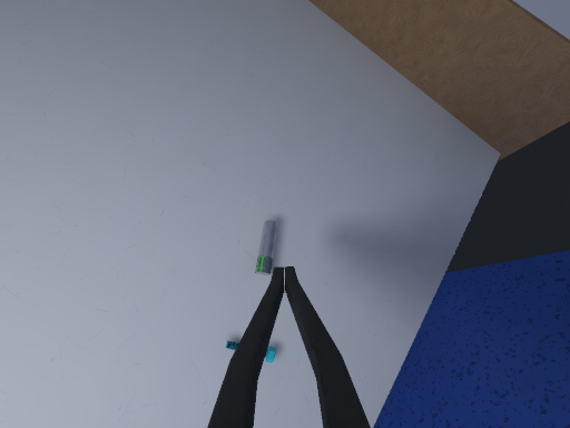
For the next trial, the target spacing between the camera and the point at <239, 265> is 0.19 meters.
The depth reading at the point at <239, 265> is 0.268 meters.
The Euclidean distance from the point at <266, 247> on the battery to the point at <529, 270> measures 0.742 meters.
